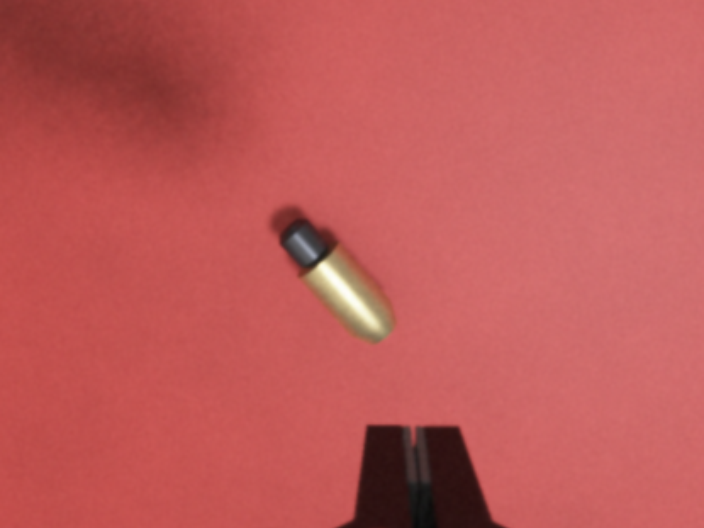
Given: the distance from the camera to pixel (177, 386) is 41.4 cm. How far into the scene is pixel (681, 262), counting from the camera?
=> 39.5 cm
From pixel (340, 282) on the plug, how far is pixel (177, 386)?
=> 9.5 cm
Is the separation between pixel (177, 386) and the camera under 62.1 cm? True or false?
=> true
